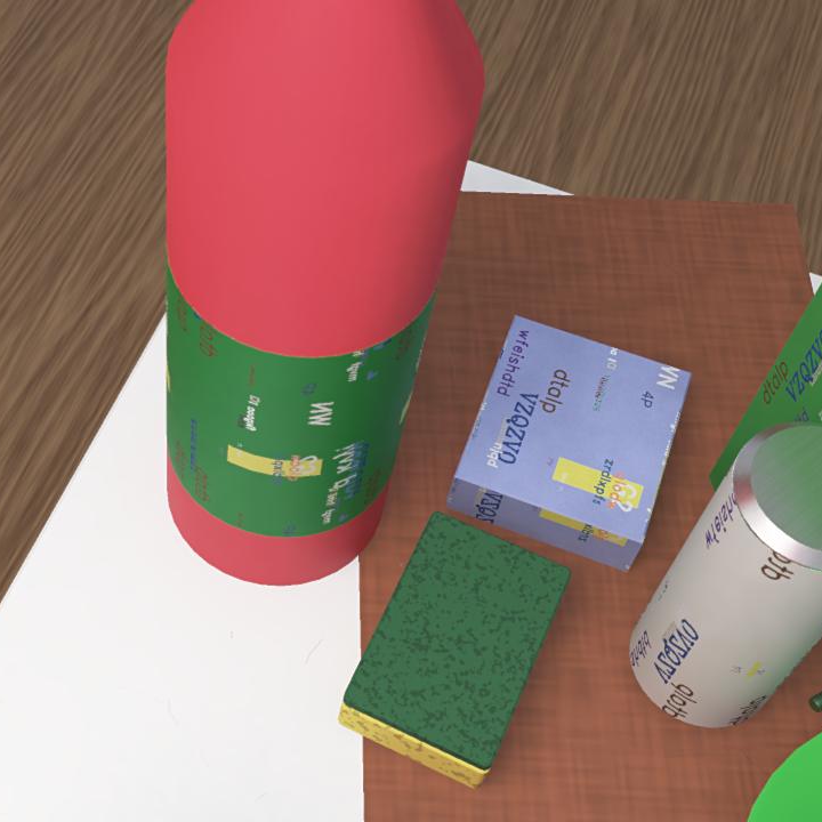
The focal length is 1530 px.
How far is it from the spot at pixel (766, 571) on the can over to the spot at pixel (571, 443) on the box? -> ~14.1 centimeters
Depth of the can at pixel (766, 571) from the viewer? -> ~46.7 centimeters
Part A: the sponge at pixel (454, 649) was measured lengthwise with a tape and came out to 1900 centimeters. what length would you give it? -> Roughly 8.9 centimeters. The 1900 centimeters figure must have the wrong number or unit.
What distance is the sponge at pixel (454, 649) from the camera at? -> ~55.2 centimeters
